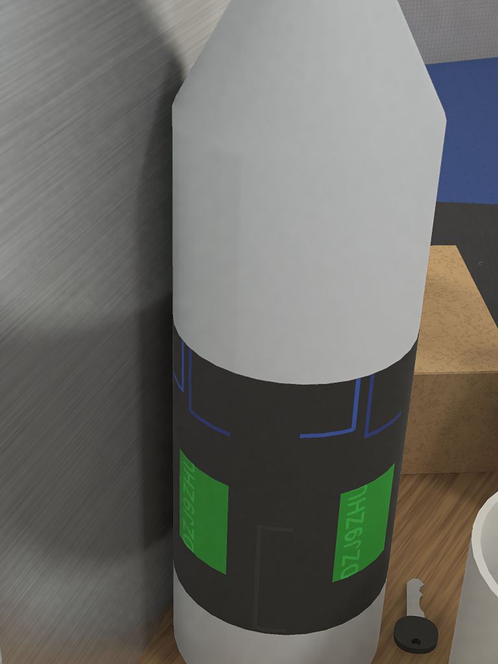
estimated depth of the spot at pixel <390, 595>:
513mm
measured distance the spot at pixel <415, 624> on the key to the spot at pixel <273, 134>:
249mm
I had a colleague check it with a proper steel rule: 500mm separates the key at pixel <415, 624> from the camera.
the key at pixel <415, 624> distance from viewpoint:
500mm
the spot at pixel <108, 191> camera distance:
356mm
